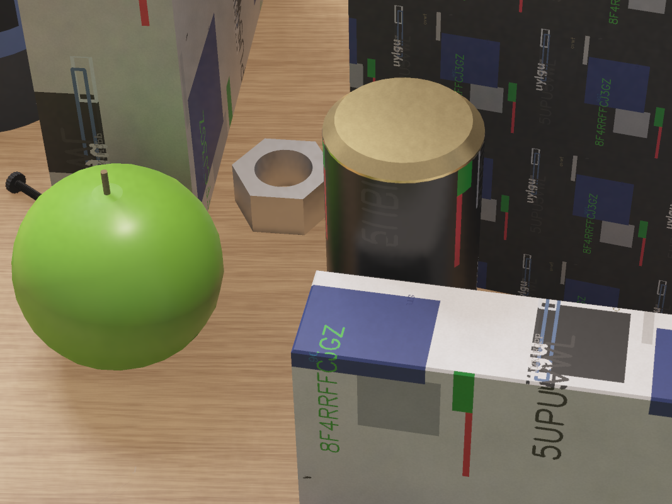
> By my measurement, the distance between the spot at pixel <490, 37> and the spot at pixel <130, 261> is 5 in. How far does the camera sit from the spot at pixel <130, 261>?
19 in
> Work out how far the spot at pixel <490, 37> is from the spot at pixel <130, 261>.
5 in
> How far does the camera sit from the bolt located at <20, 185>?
23.1 in
